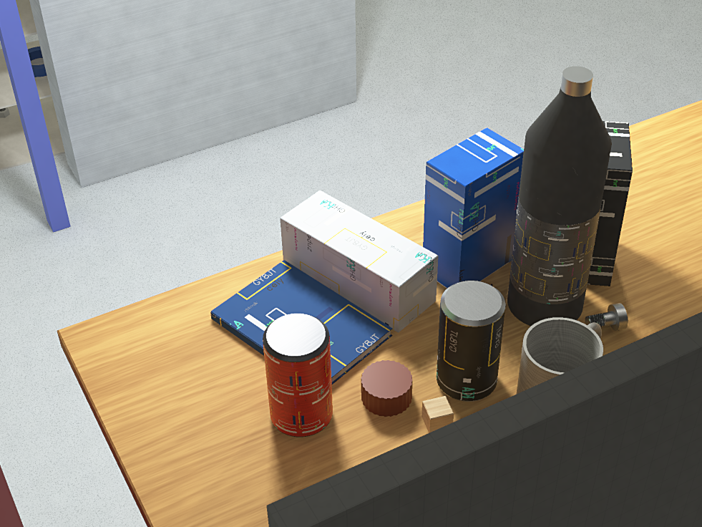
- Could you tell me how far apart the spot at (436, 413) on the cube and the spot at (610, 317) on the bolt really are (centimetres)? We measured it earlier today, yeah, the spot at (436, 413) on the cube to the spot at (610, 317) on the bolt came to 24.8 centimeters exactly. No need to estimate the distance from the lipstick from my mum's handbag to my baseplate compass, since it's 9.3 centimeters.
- 24.8 centimeters
